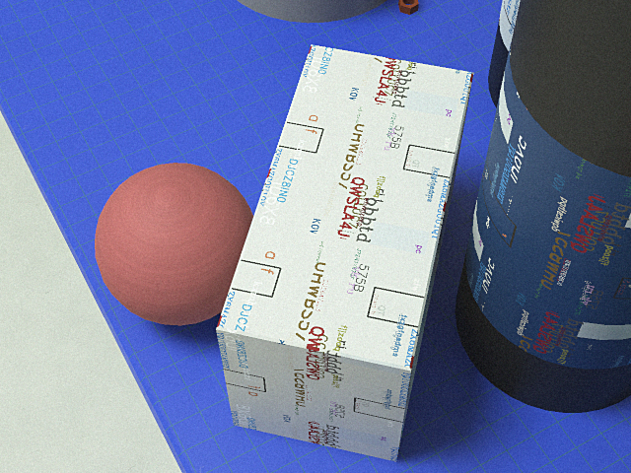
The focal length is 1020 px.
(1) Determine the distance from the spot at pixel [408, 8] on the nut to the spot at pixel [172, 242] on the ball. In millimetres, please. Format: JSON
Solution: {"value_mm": 218}
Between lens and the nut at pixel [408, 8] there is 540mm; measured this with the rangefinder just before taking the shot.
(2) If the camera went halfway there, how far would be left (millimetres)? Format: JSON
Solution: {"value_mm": 270}
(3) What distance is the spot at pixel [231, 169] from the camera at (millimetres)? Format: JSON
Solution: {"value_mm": 487}
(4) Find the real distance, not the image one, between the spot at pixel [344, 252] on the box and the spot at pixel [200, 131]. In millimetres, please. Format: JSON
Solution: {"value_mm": 163}
